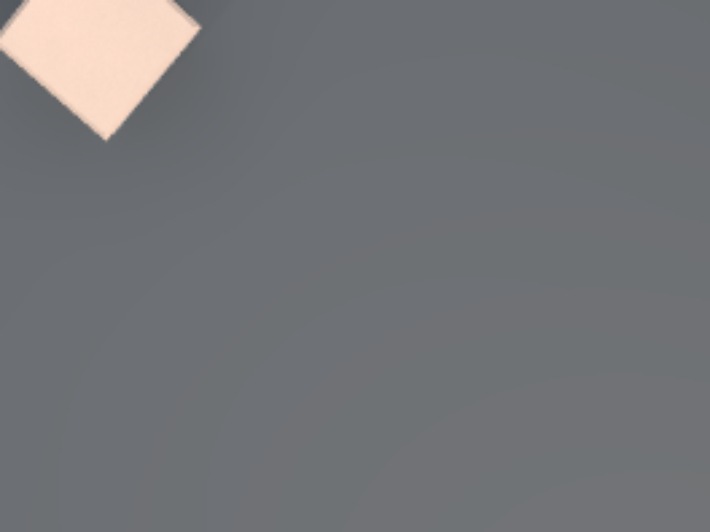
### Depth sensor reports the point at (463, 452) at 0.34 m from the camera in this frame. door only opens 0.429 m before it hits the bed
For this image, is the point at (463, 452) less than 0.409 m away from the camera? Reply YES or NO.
YES.

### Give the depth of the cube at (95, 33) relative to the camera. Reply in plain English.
0.272 m from the camera.

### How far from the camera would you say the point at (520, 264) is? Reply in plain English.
It's 0.332 m away.

